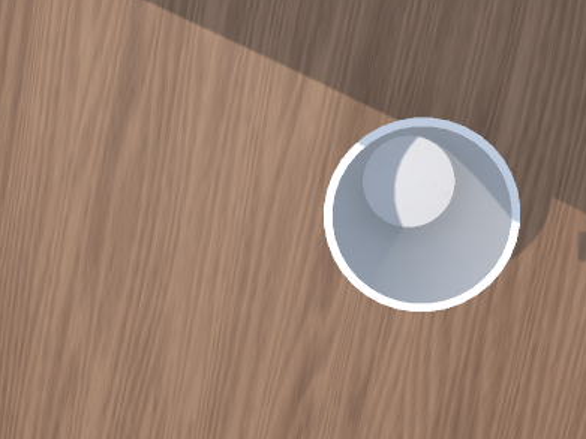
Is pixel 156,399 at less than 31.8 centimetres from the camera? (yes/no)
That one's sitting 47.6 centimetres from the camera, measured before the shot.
no
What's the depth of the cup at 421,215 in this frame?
44.8 centimetres
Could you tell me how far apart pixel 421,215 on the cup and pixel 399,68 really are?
6.9 centimetres
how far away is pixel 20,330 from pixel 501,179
25.6 centimetres
